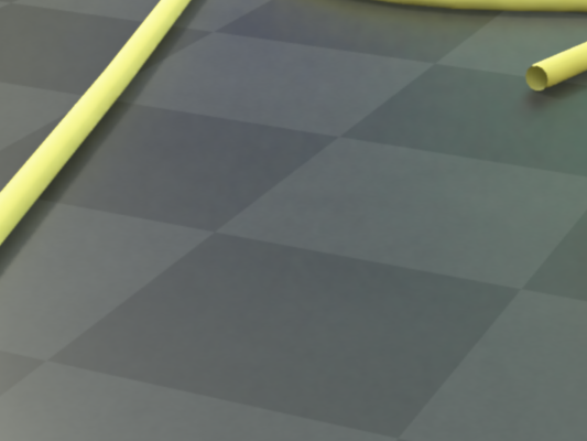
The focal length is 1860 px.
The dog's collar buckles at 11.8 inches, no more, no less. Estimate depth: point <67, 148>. Approx. 9.9 inches
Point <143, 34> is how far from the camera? Approx. 11.7 inches
